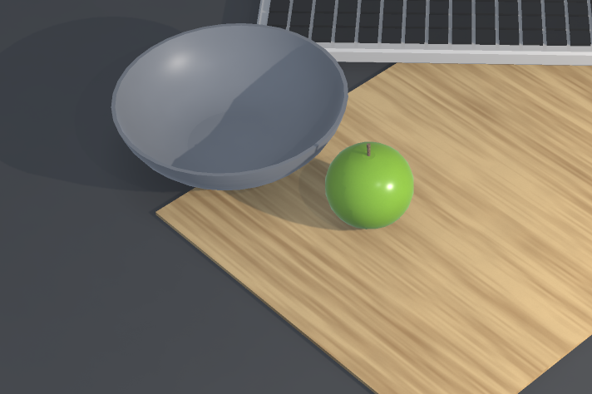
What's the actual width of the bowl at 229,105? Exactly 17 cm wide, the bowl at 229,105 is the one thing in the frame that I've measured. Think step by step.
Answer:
Actual size = 17.0 cm (given)
There's nothing to calculate: the width is 17.0 cm.
